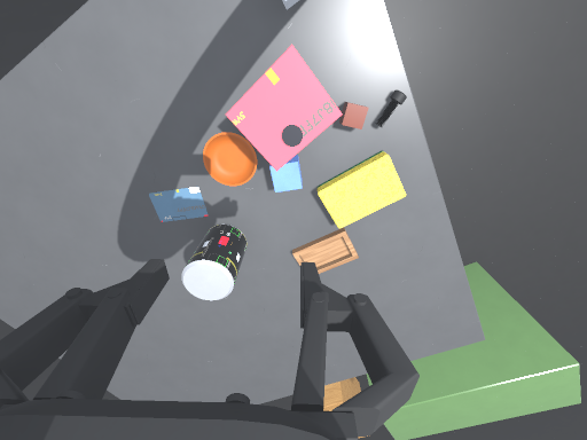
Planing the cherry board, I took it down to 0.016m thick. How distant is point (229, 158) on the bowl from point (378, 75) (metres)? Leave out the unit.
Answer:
0.234
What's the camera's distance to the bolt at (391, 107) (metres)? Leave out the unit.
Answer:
0.336
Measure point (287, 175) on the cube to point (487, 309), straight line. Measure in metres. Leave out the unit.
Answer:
1.417
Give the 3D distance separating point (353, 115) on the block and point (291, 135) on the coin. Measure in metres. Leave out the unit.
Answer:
0.104
